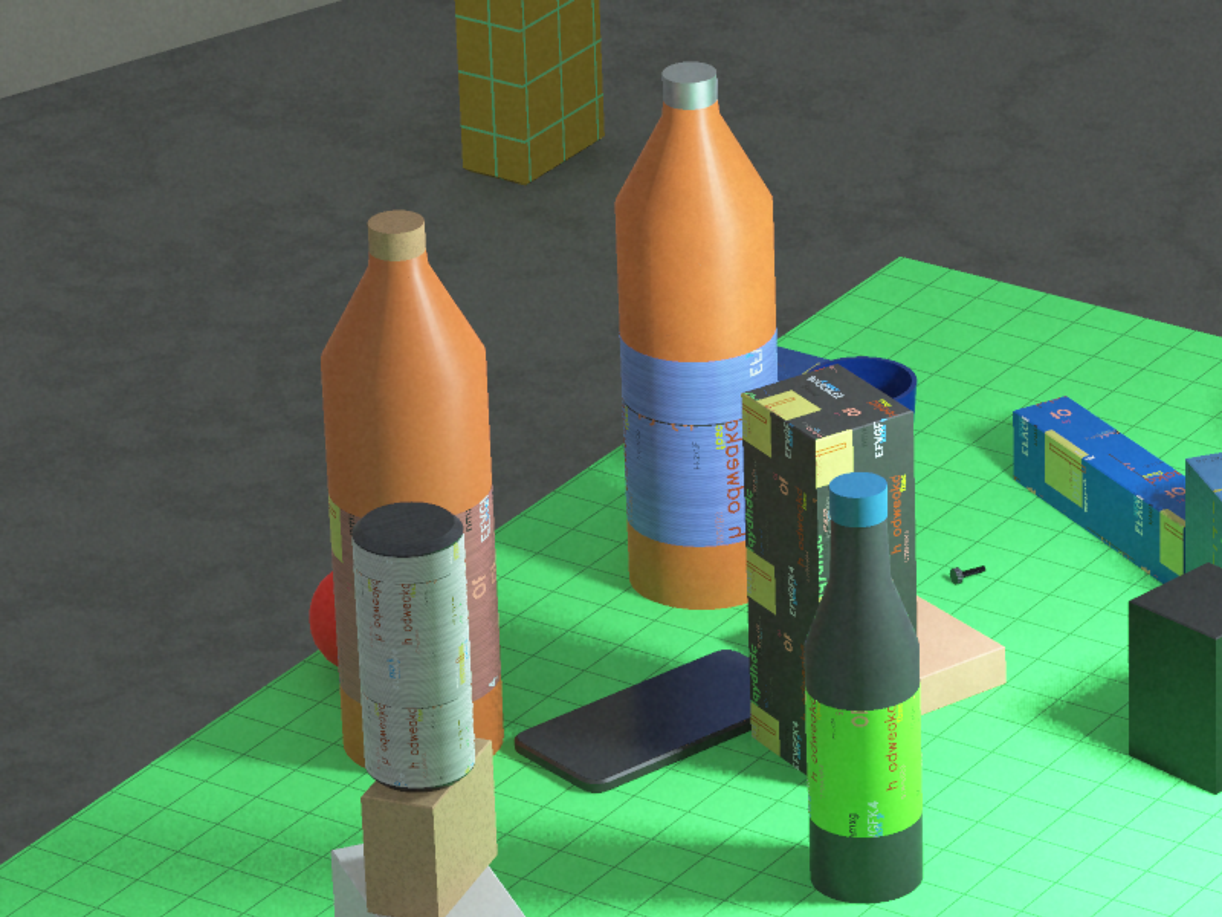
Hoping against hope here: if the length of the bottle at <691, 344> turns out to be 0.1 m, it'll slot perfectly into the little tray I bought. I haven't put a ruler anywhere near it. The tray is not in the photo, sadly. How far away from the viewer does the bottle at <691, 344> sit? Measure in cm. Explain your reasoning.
True span ≈ 31.8 cm
Edges: (688, 61), (708, 608)
Apparent span = √((708 - 688)² + (608 - 61)²) = 547 px
Focal length ≈ 7470 px
Distance from the camera = focal length × true span / apparent span = 7470 × 31.8 / 547 = 434.3 cm
